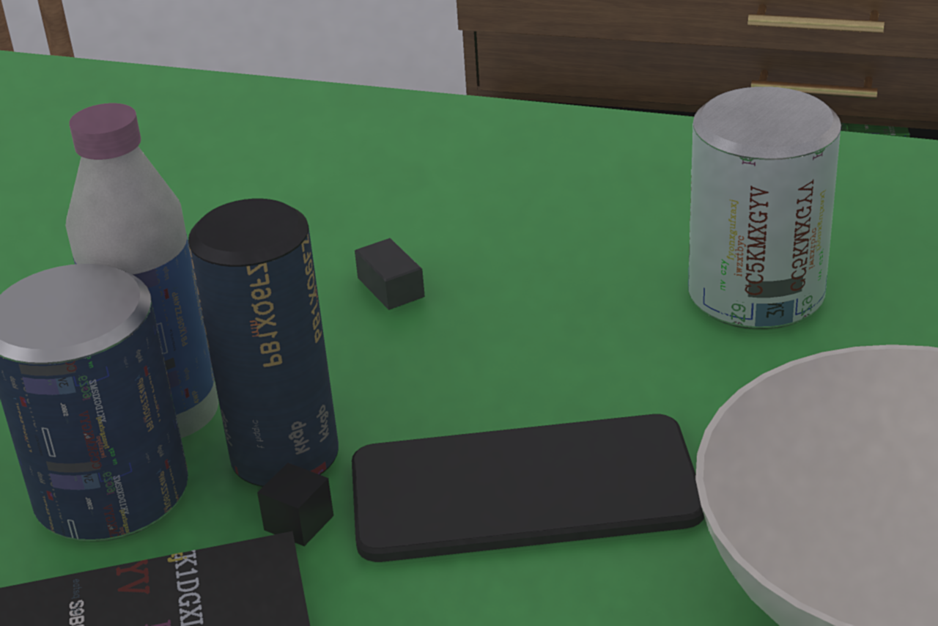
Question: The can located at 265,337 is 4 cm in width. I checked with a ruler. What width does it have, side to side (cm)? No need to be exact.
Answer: 4 cm

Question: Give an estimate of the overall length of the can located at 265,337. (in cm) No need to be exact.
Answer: 10 cm

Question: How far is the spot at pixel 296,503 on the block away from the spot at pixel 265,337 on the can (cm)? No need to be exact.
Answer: 6 cm

